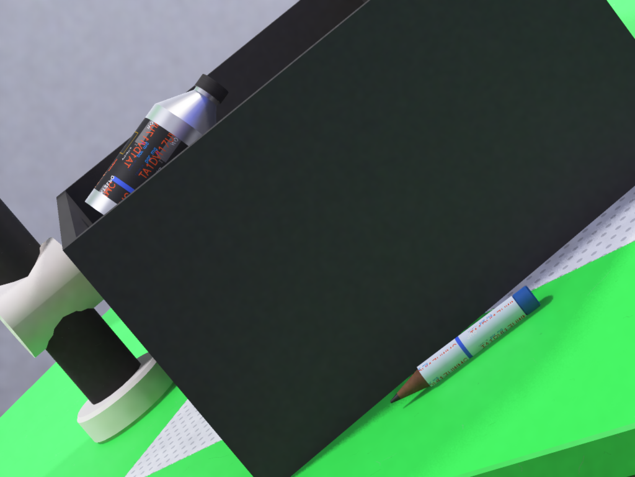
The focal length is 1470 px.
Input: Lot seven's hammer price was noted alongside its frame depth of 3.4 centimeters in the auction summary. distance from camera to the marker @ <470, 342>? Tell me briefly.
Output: Measured from the camera, the marker @ <470, 342> is 96.4 centimeters away.
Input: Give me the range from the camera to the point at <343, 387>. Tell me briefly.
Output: Seen from the camera, the point at <343, 387> lies at a depth of 101.7 centimeters.
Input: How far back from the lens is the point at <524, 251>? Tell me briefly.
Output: The point at <524, 251> has a depth from the camera of 103.3 centimeters.
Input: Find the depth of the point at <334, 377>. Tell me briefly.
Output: The z-distance from the camera to the point at <334, 377> is 101.6 centimeters.
